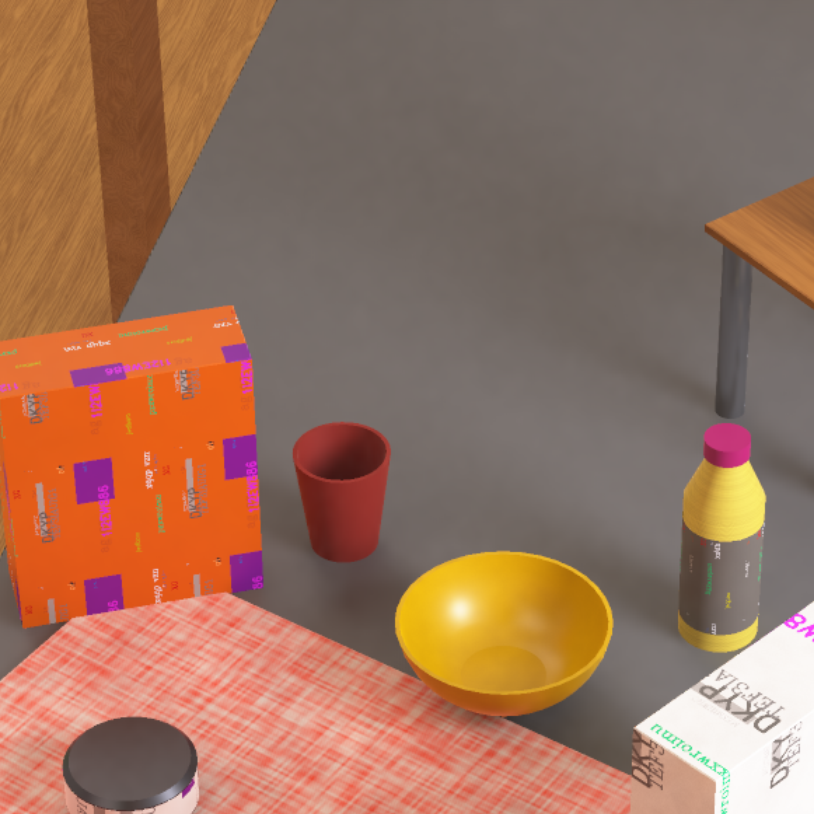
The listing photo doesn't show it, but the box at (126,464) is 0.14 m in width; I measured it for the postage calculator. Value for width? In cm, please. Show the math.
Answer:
True size = 14.0 cm, as given
So the width is 14.0 cm.
